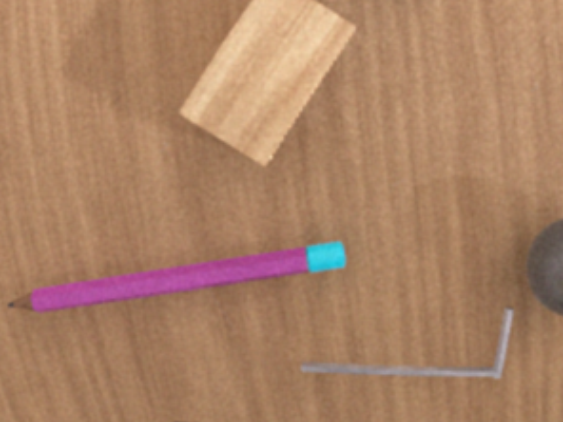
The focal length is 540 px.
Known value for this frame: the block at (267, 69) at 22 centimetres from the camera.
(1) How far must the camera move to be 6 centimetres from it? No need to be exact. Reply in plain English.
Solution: It works out to 16 centimetres.
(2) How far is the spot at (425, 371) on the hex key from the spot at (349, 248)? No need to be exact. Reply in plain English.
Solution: Straight line: 8 centimetres.
